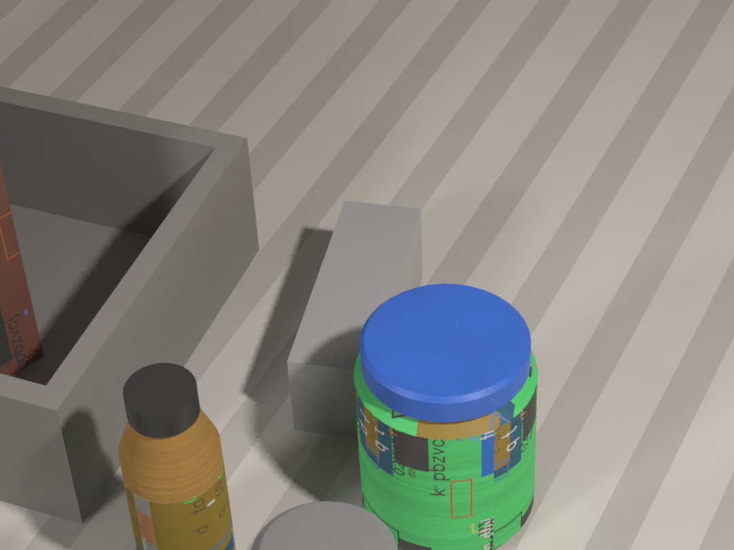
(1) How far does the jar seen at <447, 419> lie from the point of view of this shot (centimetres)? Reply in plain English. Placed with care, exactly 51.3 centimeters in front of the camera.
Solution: Using the given value, 51.3 centimeters.
